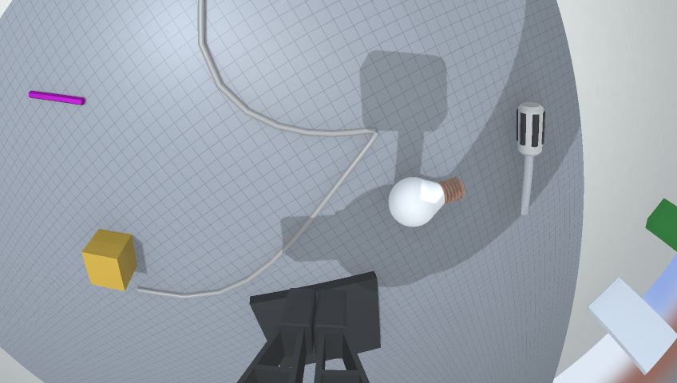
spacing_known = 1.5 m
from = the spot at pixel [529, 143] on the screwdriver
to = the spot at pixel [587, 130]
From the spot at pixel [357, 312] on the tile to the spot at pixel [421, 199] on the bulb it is 0.145 m.
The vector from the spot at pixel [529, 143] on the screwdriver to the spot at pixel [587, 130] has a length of 1.5 m.
